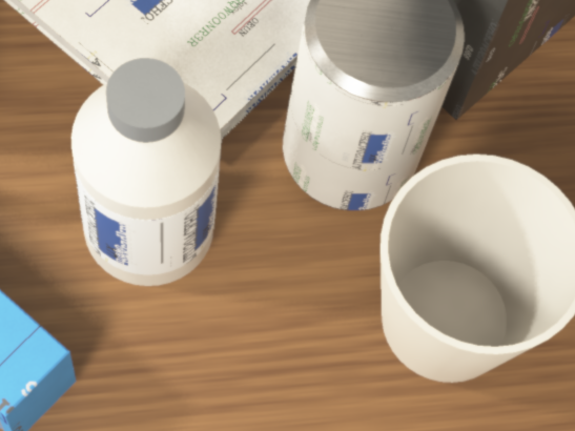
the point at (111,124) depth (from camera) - 546 millimeters
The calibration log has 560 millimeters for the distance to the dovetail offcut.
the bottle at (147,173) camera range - 556 millimeters
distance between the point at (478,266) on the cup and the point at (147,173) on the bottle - 182 millimeters
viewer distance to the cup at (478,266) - 660 millimeters
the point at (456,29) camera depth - 575 millimeters
